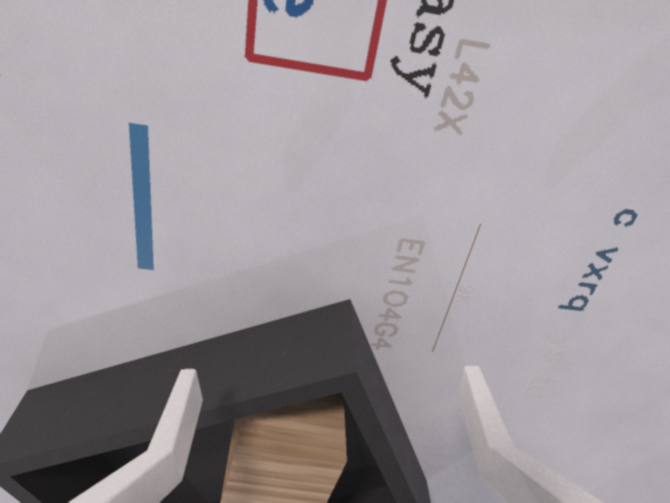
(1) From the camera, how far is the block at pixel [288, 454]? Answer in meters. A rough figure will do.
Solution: The block at pixel [288, 454] sits about 0.17 m away.
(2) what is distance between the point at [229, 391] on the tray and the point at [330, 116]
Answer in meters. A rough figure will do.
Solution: roughly 0.1 m
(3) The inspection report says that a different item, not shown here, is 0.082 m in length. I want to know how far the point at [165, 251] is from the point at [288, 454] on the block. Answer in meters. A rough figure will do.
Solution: About 0.08 m apart.
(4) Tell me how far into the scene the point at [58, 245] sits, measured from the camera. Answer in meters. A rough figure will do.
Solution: About 0.17 m.
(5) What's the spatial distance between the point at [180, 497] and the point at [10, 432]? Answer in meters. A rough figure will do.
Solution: Looks like 0.09 m.
